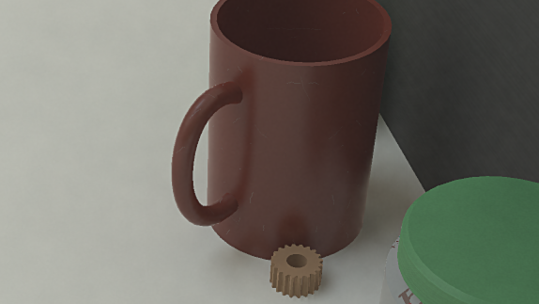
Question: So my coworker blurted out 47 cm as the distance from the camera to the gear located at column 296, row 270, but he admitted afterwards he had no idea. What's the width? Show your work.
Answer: Distance ≈ 47.9 cm
Opposite edges: (271, 268), (321, 273)
Apparent span = sqrt((321 - 271)^2 + (273 - 268)^2) = 50 px
Focal length ≈ 1020 px
Actual span = distance * apparent span / focal length = 47.9 * 50 / 1020 = 2.3 cm
